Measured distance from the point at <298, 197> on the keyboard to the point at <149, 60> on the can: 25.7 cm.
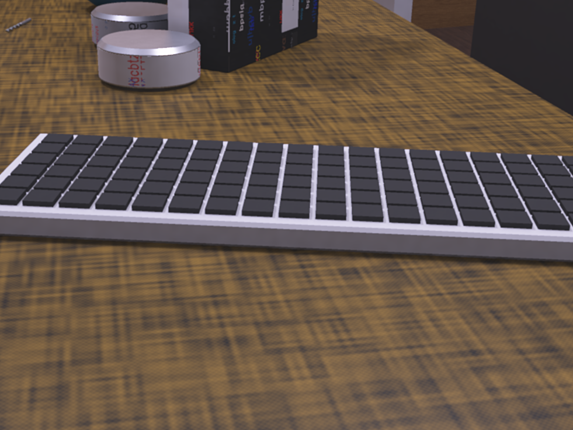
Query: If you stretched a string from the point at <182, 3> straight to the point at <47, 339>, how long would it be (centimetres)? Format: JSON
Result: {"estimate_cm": 43.3}
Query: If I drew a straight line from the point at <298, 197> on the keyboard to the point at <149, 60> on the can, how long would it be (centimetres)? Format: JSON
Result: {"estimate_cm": 25.7}
